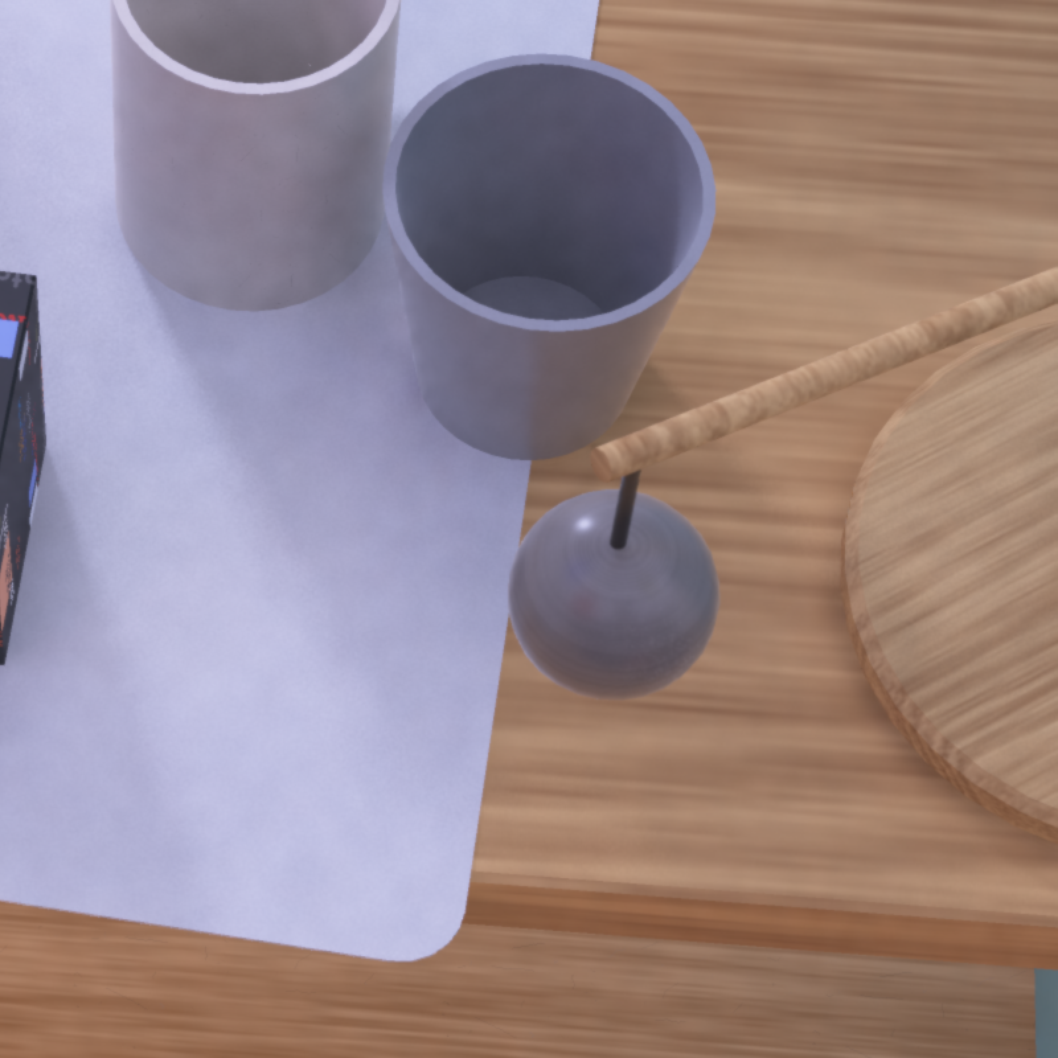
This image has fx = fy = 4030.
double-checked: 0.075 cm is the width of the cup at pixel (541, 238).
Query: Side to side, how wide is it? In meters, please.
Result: 0.075 cm can't be right. It looks like about 0.075 meters.
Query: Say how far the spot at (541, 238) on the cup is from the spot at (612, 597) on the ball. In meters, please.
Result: 0.245 meters
